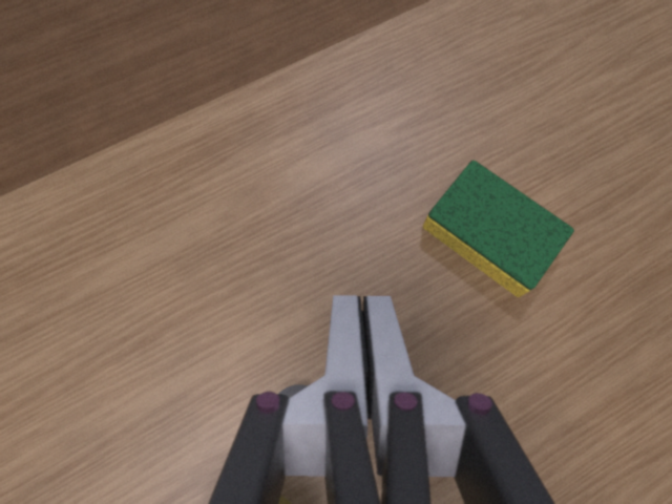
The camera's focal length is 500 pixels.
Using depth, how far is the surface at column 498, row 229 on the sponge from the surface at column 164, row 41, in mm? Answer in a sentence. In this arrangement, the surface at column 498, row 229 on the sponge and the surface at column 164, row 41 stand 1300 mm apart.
You said it's 1300 mm.
